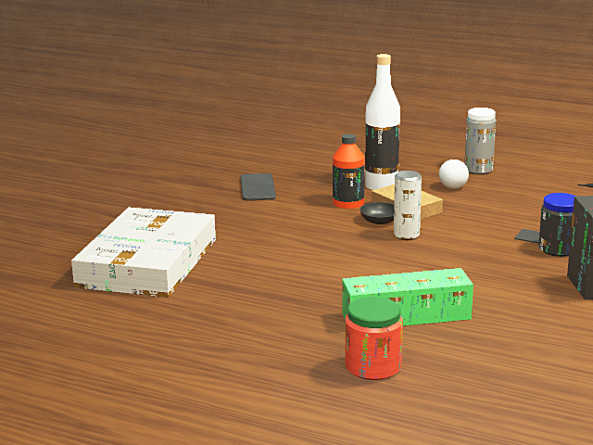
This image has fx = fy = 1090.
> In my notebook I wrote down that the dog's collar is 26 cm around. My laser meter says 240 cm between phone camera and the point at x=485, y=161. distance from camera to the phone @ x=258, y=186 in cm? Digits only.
234
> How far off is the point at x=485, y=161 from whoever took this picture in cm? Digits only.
240
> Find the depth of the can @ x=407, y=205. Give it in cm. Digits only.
206
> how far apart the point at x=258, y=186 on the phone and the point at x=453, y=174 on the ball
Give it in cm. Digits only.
42
